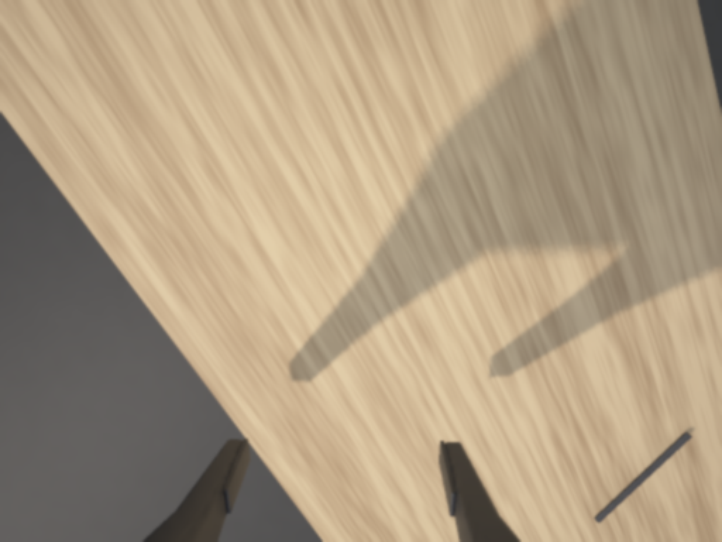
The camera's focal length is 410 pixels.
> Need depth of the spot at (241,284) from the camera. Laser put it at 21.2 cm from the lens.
21.2 cm
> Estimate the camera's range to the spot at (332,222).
20.1 cm
